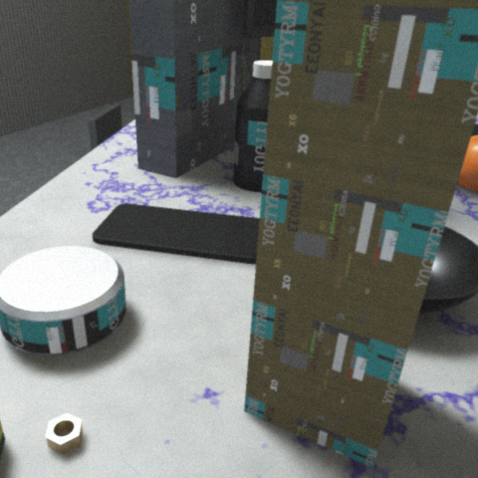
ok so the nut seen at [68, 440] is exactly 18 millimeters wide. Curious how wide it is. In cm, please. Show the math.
Actual size ≈ 1.8 cm (from the question)
So the width is 1.8 cm.
